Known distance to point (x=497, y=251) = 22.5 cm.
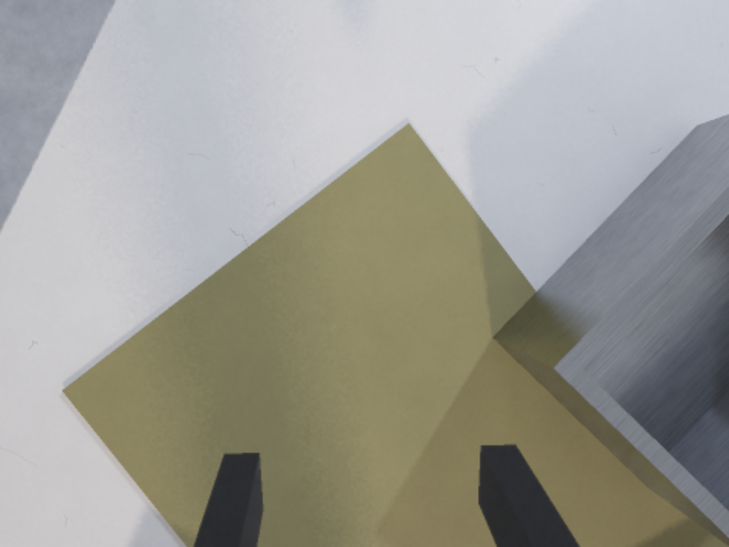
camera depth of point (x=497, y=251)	22.5 cm
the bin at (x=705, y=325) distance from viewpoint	23 cm
